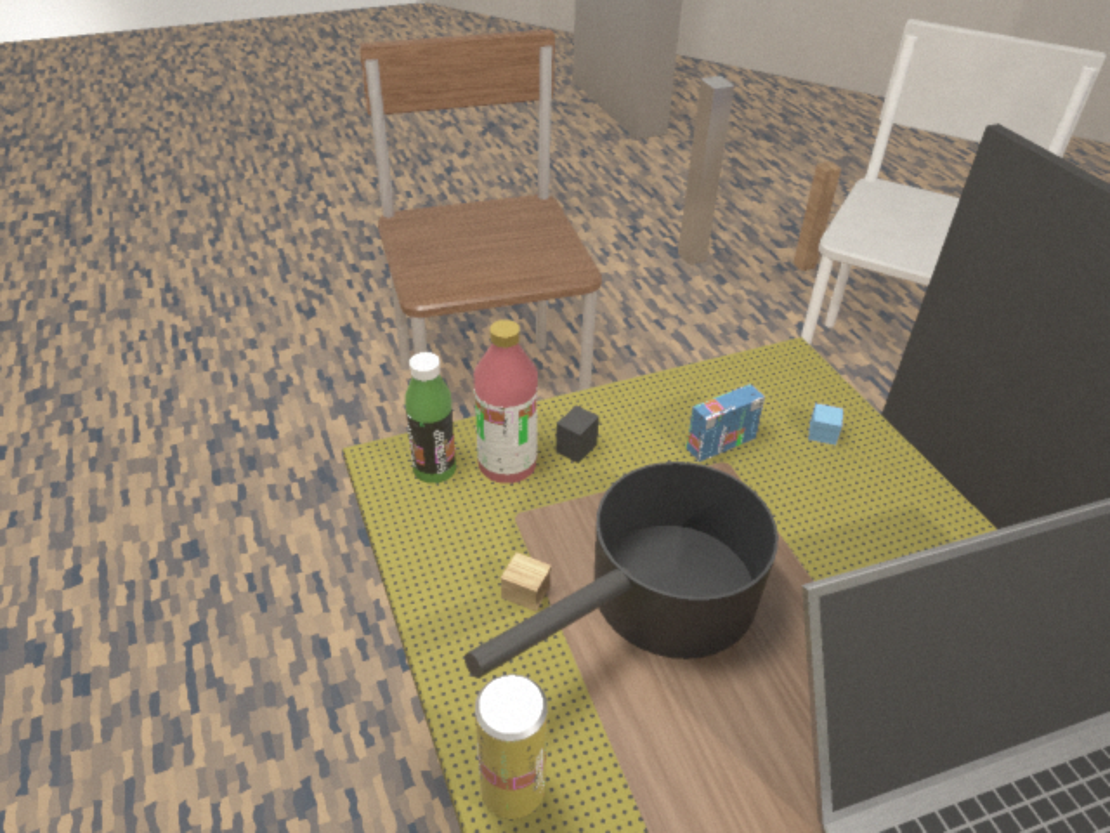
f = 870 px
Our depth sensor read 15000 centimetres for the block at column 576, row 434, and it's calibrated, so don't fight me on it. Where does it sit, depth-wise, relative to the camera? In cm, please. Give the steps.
15000 centimetres can't be right, so I'll go by the picture.
Physical size: about 5.3 cm
Endpoints: (556, 423), (595, 443)
Apparent size = sqrt((595 - 556)^2 + (443 - 423)^2) = 44 px
Distance = focal length * physical size / apparent size = 870 * 5.3 / 44 = 104.8 cm
